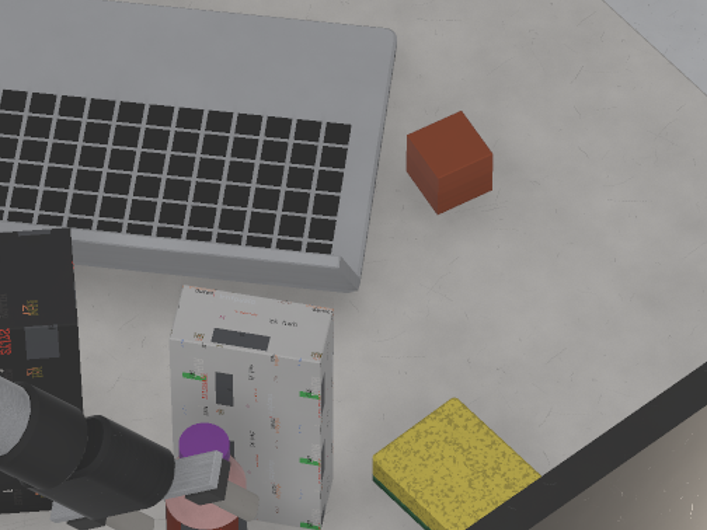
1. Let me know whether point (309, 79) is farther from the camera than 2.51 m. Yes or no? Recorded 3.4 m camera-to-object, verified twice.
yes
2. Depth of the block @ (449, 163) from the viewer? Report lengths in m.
The depth is 3.33 m.
